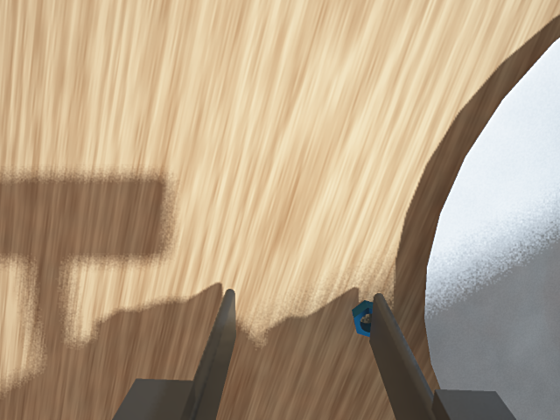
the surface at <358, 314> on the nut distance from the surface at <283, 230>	0.047 m.
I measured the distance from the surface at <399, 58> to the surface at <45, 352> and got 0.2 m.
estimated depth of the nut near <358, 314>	0.143 m.
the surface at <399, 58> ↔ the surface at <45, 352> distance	0.2 m.
